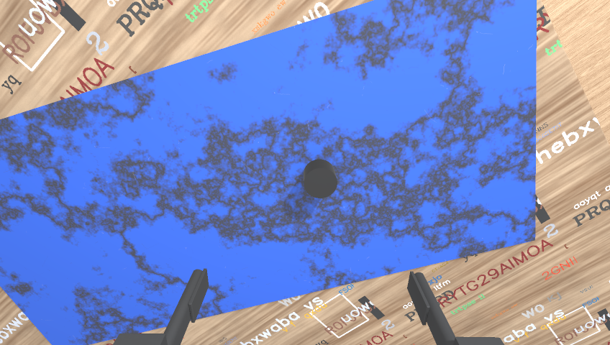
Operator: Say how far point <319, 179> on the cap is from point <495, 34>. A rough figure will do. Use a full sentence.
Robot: Between point <319, 179> on the cap and point <495, 34>, the distance is 9 inches.
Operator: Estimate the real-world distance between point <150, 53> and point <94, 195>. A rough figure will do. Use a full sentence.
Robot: The Euclidean distance from point <150, 53> to point <94, 195> measures 7 inches.
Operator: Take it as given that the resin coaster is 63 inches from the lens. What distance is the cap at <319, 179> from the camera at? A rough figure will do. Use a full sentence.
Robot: Measured from the camera, the cap at <319, 179> is 13 inches away.
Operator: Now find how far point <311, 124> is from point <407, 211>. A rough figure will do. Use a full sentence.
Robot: As the crow flies, point <407, 211> to point <311, 124> is 6 inches.
